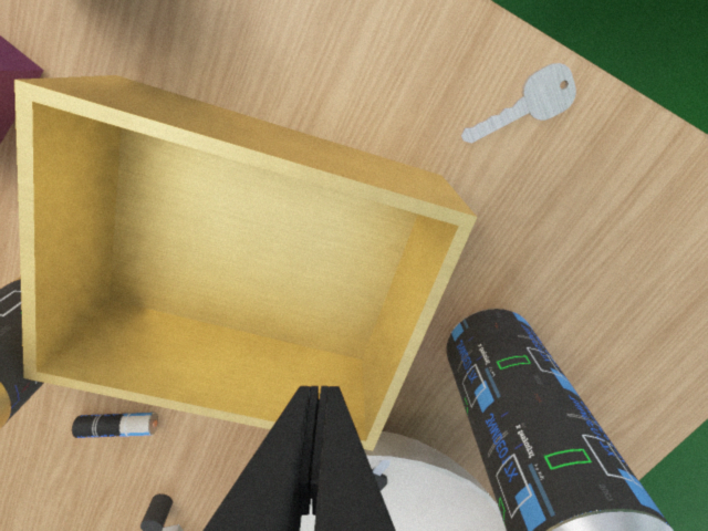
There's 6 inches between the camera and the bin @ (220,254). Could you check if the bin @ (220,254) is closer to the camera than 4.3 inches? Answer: nope
